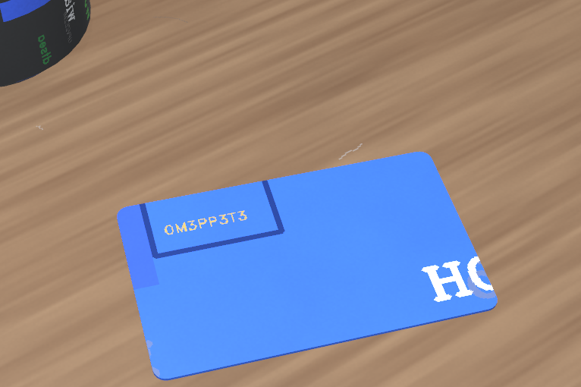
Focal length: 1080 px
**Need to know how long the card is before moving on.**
8.6 centimeters

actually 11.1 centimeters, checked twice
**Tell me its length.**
11.1 centimeters

